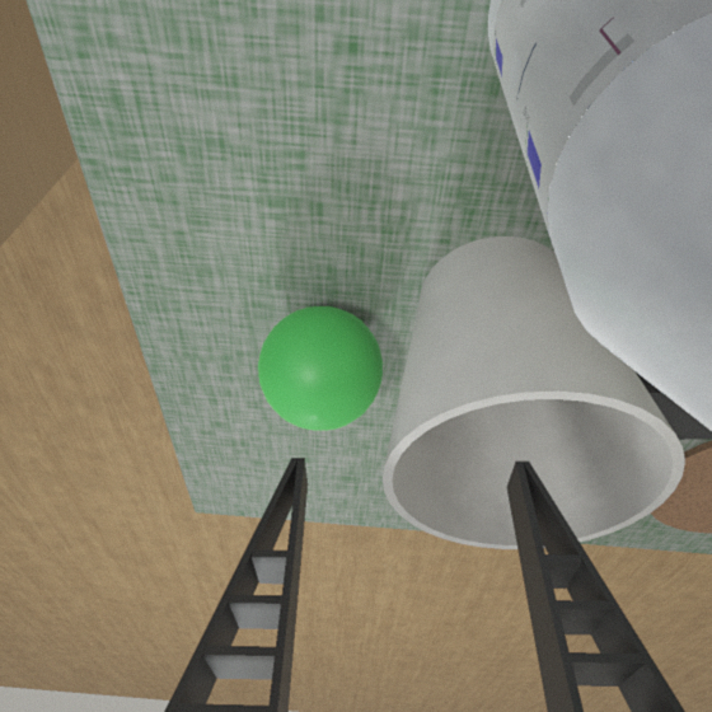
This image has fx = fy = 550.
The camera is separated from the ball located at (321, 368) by 20 centimeters.
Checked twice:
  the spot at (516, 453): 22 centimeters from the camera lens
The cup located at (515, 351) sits 15 centimeters from the camera.
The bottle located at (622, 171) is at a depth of 7 centimeters.
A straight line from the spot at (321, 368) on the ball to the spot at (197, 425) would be 13 centimeters long.
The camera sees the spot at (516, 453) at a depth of 22 centimeters.
